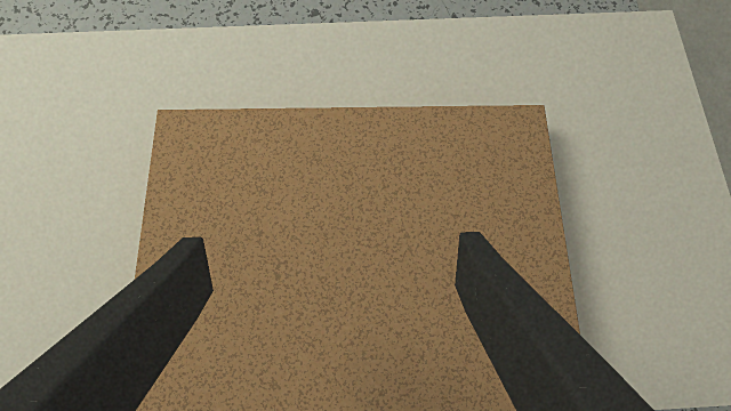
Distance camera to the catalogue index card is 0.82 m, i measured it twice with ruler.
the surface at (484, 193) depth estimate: 0.25 m.
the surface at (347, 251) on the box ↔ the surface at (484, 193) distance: 0.09 m.
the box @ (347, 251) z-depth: 0.23 m.
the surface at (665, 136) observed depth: 0.29 m.
